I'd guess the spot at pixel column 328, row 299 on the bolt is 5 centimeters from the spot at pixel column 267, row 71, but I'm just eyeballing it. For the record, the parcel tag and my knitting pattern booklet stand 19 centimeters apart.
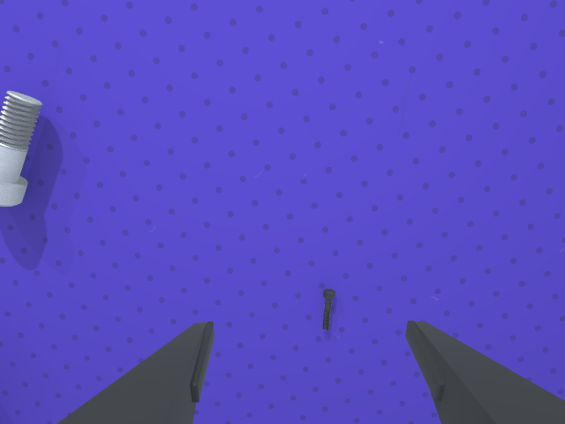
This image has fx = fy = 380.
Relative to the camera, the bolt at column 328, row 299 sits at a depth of 16 centimeters.
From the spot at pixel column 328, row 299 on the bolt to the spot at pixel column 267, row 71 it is 10 centimeters.
